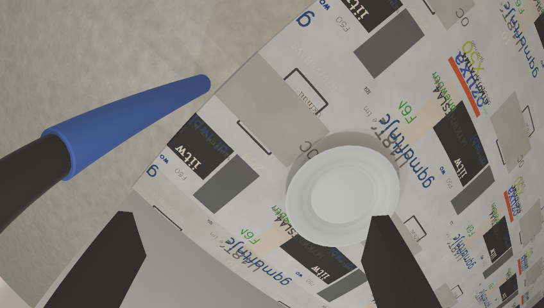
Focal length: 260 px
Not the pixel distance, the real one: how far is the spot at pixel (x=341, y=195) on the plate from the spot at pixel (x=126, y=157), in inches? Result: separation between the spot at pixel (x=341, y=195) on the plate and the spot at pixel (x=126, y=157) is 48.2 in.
48.2
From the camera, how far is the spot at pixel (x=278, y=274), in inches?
15.3
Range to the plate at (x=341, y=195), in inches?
13
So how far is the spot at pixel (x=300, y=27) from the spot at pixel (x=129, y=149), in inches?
47.7
